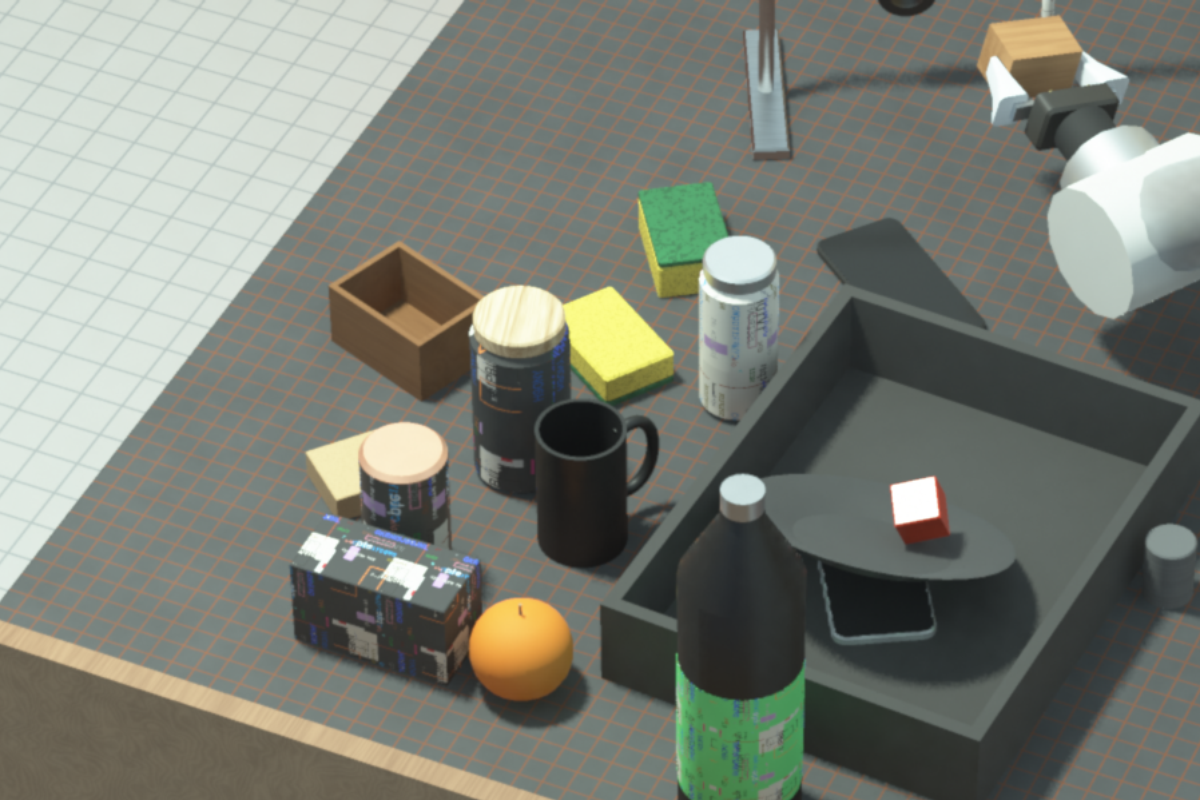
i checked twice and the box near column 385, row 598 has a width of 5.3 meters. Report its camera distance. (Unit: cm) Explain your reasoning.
5.3 meters can't be right, so I'll go by the picture.
Physical size ≈ 9.5 cm
Edge pixels: (364, 659), (402, 536)
Size in the image = √((402 − 364)² + (659 − 536)²) = 129 px
Focal length ≈ 5270 px
Distance from the camera = focal length × physical size / size in the image = 5270 × 9.5 / 129 = 388.1 cm
